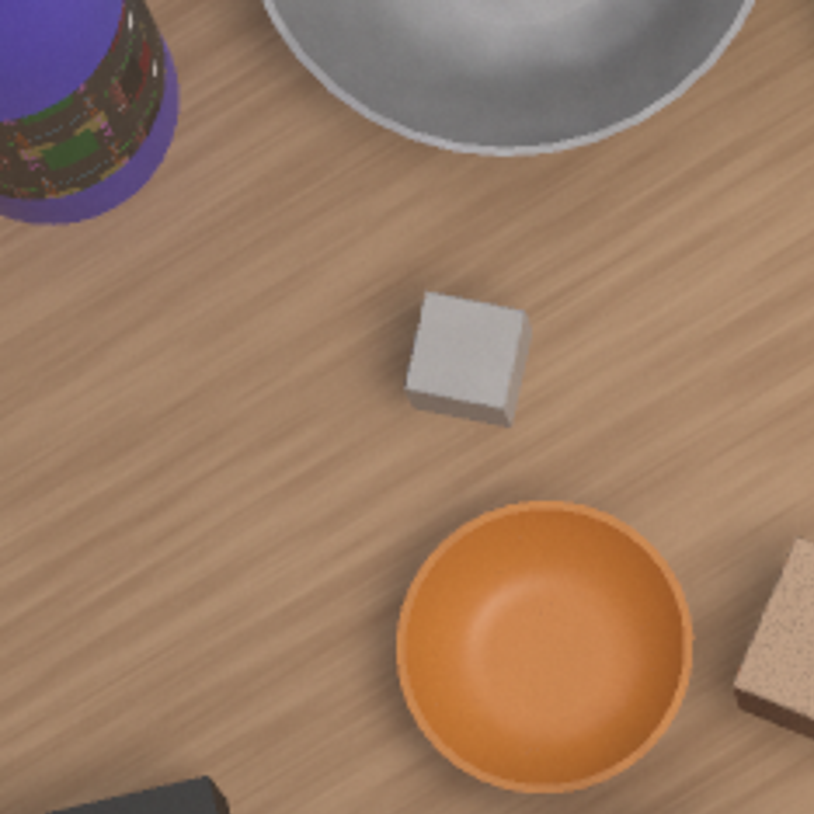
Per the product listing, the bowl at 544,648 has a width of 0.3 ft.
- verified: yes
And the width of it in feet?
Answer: 0.3
